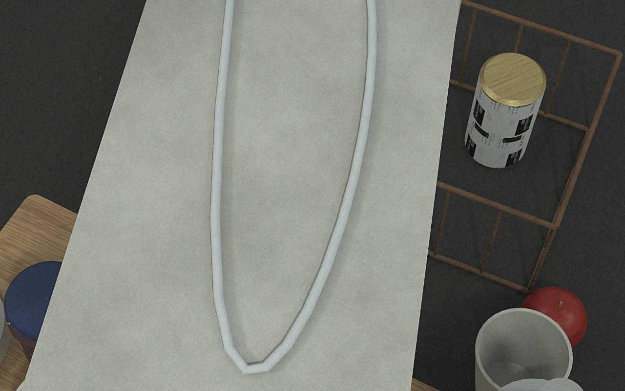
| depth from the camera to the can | 40.7 inches |
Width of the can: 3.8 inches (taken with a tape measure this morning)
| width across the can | 3.8 inches |
